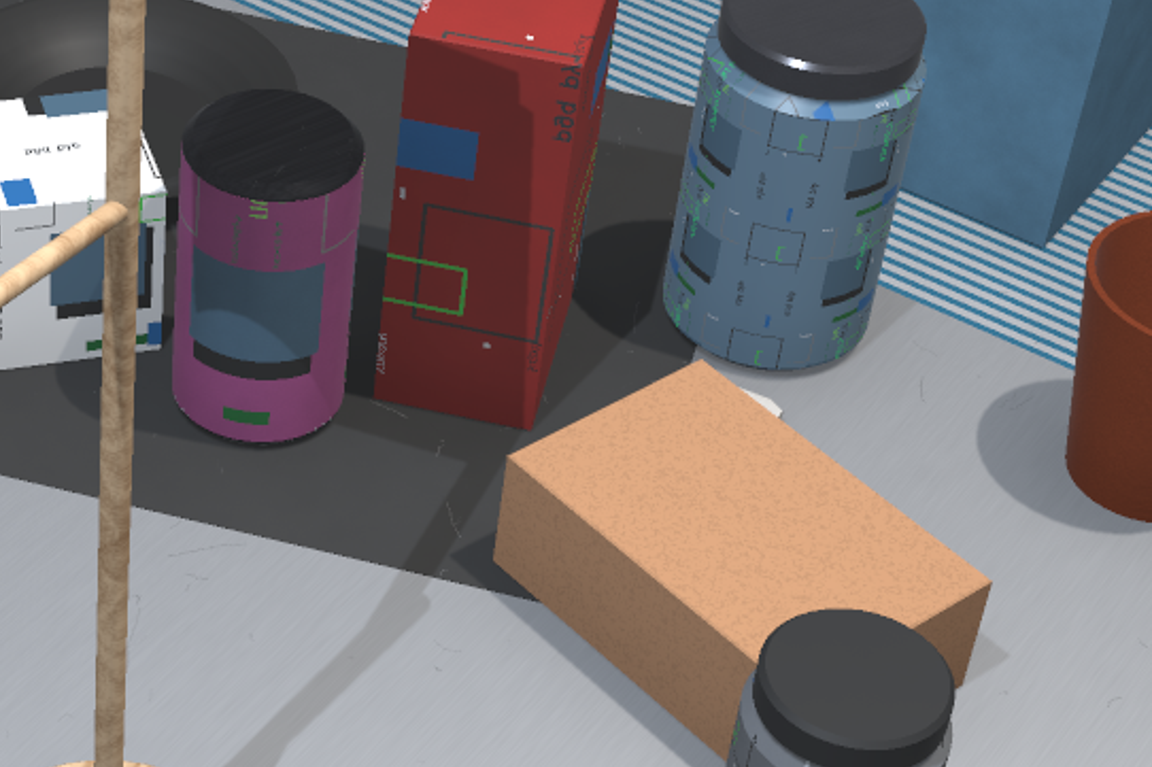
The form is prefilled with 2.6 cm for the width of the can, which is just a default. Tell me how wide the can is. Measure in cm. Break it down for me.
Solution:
Depth ≈ 112.3 cm
Endpoints: (177, 262), (354, 270)
Span in pixels = √((354 − 177)² + (270 − 262)²) = 177 px
Focal length ≈ 3110 px
True span = depth × span in pixels / focal length = 112.3 × 177 / 3110 = 6.4 cm
